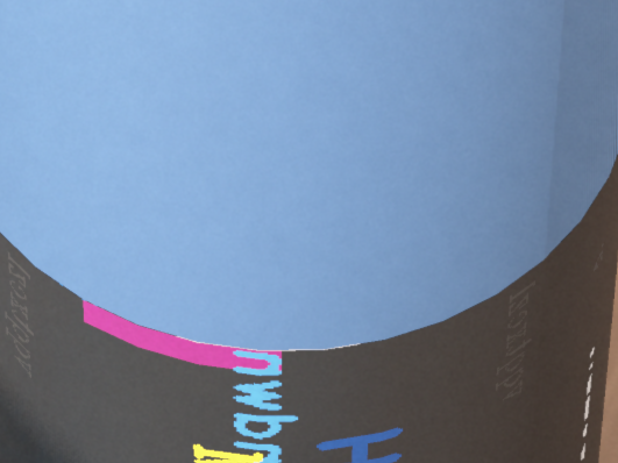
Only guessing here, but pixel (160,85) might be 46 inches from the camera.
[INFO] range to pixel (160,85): 24.5 inches
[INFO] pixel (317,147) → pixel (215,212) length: 0.7 inches
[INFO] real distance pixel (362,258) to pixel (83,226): 1.3 inches
